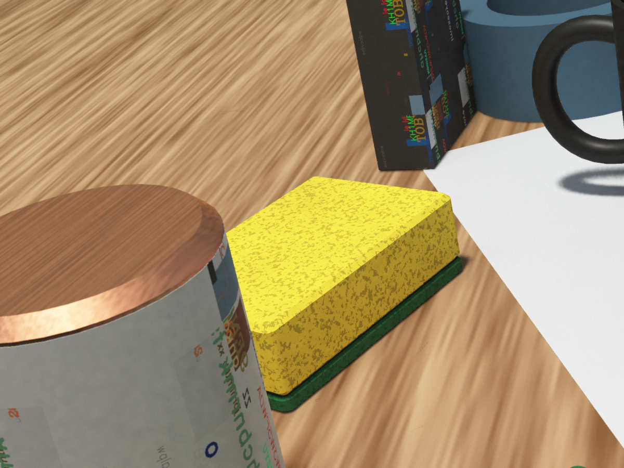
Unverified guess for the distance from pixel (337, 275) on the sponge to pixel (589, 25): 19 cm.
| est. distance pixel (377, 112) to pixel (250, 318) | 19 cm. |
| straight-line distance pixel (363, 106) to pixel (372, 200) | 20.9 cm. |
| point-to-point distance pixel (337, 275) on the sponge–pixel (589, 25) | 14.4 cm. |
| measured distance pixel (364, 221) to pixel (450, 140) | 14.9 cm. |
